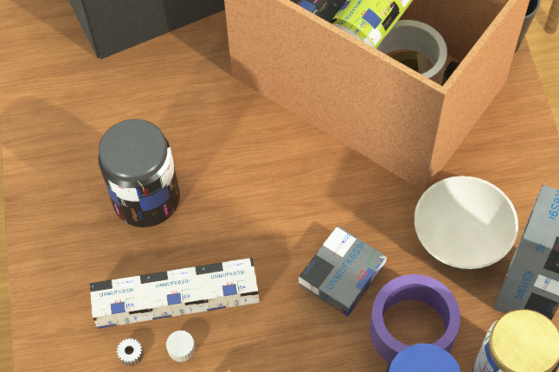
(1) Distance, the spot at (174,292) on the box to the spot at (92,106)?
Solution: Roughly 307 mm in a straight line.
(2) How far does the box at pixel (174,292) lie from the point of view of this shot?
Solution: Close to 1255 mm.
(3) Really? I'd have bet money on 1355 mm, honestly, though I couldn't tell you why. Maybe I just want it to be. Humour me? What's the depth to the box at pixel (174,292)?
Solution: The box at pixel (174,292) sits about 1255 mm away.
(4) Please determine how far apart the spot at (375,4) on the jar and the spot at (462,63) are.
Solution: Straight line: 145 mm.
